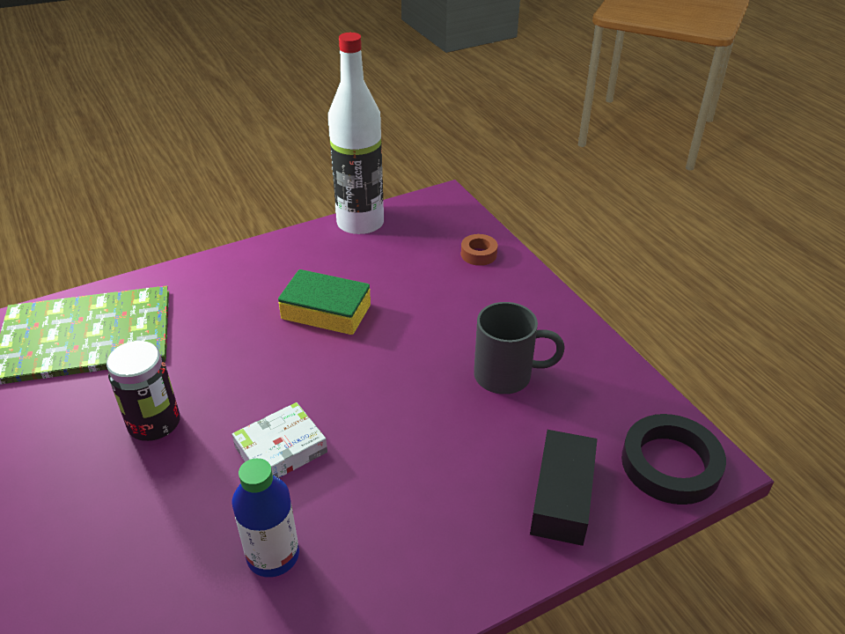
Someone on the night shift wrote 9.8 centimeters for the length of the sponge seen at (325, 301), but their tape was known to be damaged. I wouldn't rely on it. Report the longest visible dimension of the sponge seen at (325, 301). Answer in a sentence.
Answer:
I make the sponge seen at (325, 301) about 11.8 centimeters.
